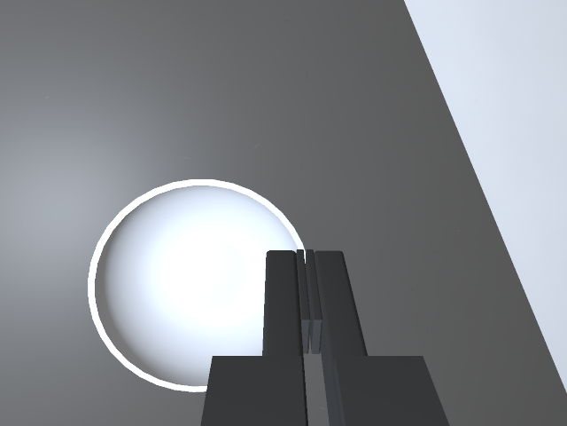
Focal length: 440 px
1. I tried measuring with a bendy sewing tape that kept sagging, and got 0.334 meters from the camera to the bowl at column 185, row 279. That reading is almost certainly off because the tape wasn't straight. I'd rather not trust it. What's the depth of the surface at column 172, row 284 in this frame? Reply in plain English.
Along the camera's viewing axis, the surface at column 172, row 284 is 0.24 meters out.
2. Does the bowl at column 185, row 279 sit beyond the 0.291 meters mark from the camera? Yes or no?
No.
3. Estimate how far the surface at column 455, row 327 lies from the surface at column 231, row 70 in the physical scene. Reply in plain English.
In the real scene, the surface at column 231, row 70 and the surface at column 455, row 327 are separated by 0.204 meters, point to point.
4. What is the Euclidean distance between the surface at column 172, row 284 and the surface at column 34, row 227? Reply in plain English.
Taking depth into account, the surface at column 172, row 284 and the surface at column 34, row 227 are 0.077 meters apart.
